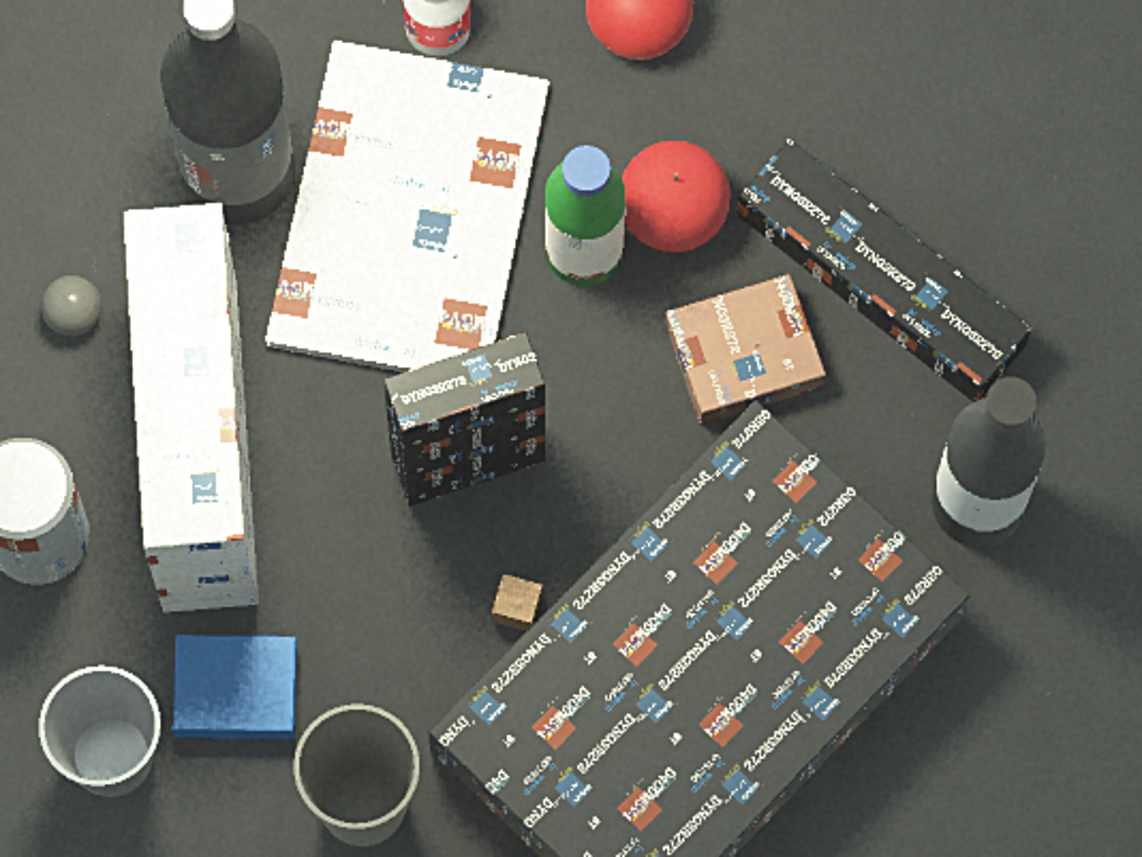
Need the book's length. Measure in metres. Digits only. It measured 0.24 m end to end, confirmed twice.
0.24
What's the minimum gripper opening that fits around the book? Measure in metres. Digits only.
0.16
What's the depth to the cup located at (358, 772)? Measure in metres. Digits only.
3.34
